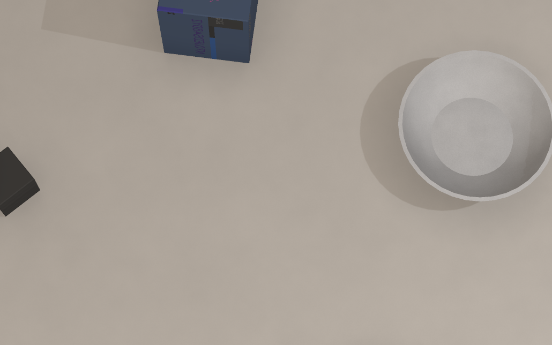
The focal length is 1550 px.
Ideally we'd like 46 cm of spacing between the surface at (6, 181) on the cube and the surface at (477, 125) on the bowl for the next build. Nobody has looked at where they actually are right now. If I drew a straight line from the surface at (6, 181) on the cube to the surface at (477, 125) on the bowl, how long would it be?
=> around 34.9 cm
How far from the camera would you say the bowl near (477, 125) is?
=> around 115.4 cm
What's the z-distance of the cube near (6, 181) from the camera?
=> around 111 cm
